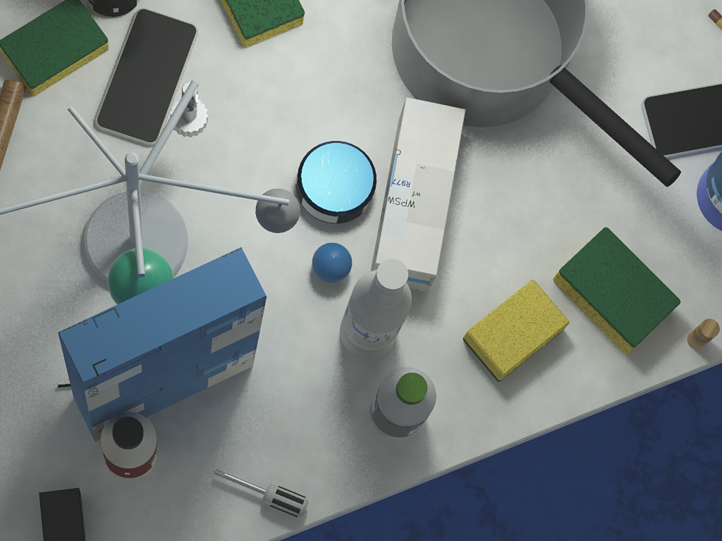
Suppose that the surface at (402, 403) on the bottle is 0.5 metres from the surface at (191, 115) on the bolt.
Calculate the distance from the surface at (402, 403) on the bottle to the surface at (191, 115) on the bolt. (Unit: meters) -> 0.5 metres
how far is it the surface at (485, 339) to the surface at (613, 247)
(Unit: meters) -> 0.24 metres
